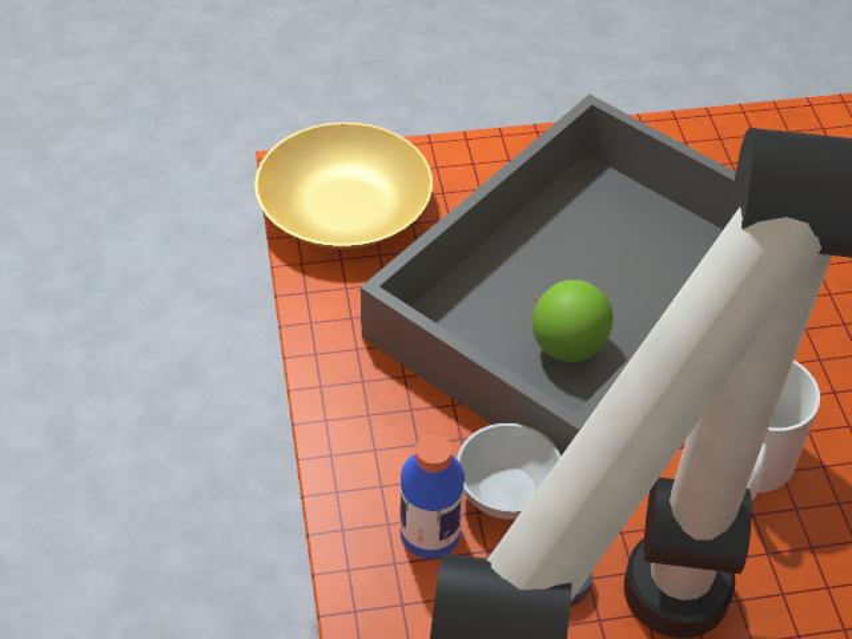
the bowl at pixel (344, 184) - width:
18.8 centimetres
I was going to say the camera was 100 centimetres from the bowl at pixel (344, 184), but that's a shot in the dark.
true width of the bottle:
5.2 centimetres
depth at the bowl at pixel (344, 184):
155.9 centimetres
